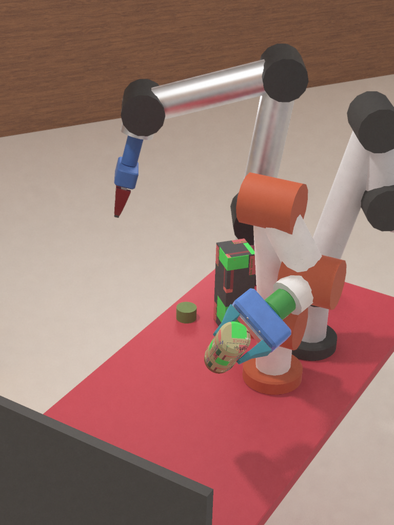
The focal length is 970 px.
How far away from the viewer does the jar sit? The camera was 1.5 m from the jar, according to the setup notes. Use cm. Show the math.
Distance from the camera ≈ 150.0 cm (your figure)
So the depth is 150.0 cm.
